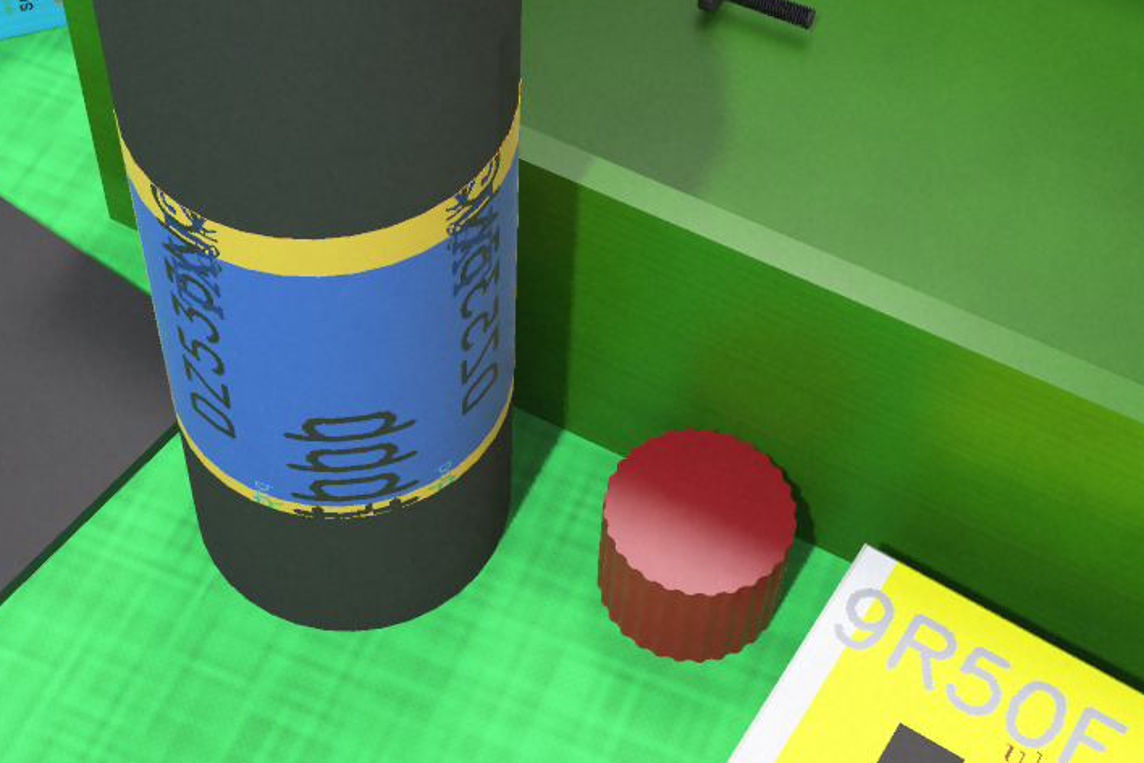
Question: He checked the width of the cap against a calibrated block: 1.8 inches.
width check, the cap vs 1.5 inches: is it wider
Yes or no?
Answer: Yes

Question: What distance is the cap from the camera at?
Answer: The depth is 20.2 inches.

